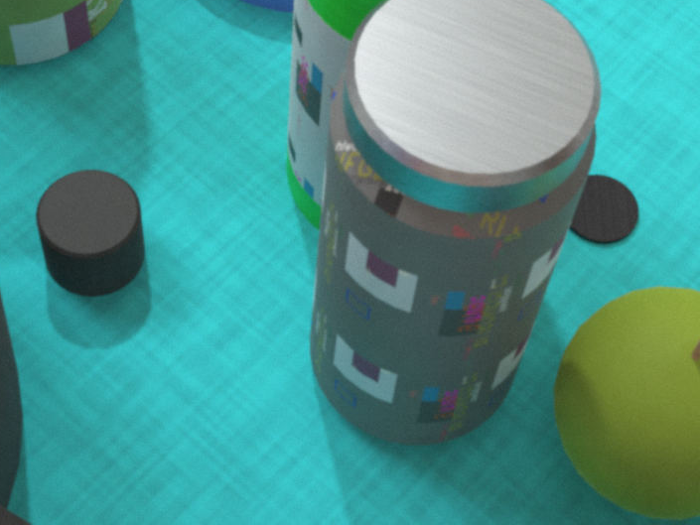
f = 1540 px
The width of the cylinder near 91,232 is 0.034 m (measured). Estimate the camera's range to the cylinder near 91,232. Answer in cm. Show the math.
Real span ≈ 3.4 cm (as stated)
Endpoints: (42, 244), (141, 222)
Span in the image = √((141 - 42)² + (244 - 222)²) = 101 px
Distance from the camera = focal length × real span / span in the image = 1540 × 3.4 / 101 = 51.8 cm
